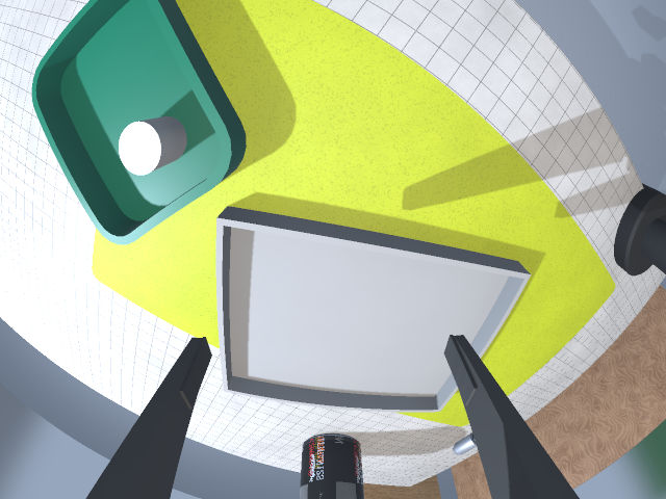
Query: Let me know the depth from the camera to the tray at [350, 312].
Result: 214 mm
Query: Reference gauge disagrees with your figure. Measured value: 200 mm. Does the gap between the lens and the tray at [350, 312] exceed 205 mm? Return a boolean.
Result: false
